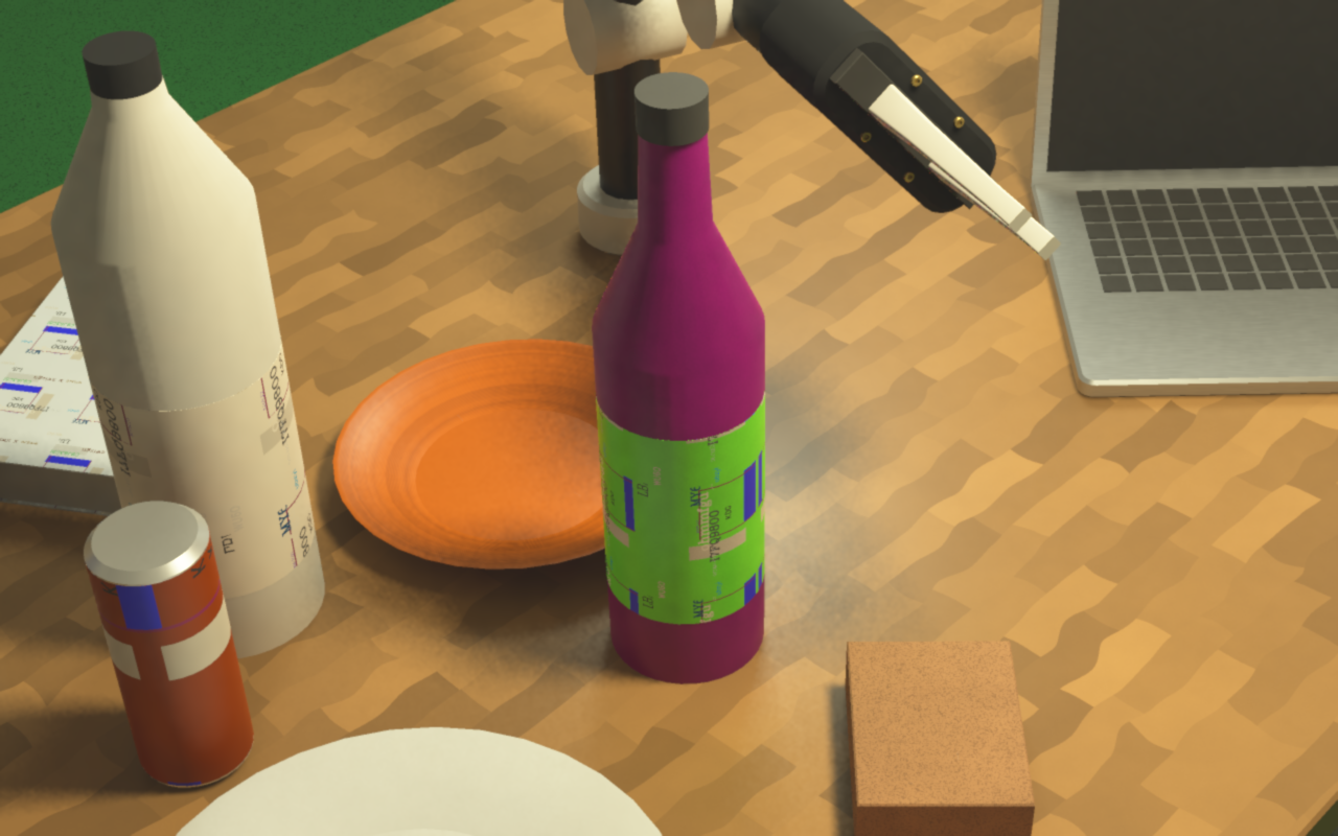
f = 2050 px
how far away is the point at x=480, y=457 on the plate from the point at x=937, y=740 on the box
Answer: Just about 12.9 inches.
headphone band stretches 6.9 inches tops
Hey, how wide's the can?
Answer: That'd be about 2 inches.
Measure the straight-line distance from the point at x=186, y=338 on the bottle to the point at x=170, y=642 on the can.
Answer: Roughly 5.2 inches in a straight line.
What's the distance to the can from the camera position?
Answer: Approximately 34.5 inches.
